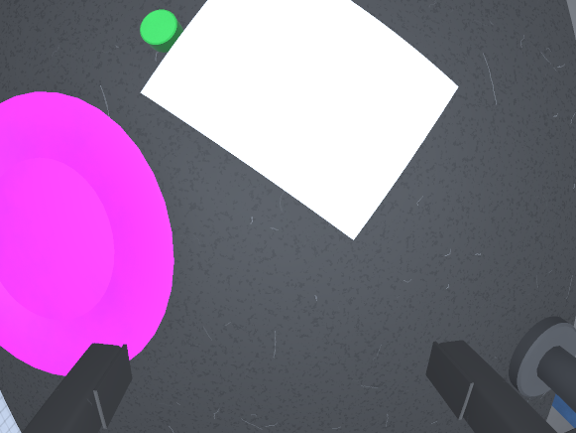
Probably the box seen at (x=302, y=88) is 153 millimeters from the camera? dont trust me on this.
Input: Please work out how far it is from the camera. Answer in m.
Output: Roughly 0.174 m.
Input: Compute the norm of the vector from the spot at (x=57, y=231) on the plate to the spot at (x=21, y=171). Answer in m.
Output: Roughly 0.062 m.
